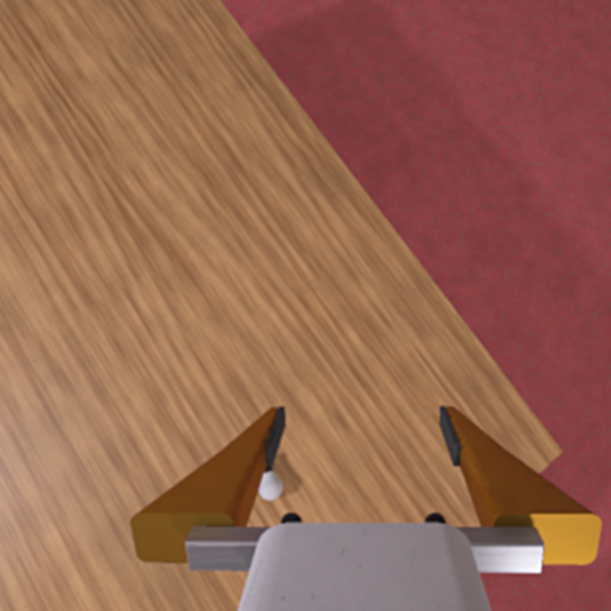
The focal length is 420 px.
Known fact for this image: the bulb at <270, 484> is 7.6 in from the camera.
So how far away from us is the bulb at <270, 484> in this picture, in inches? 7.6
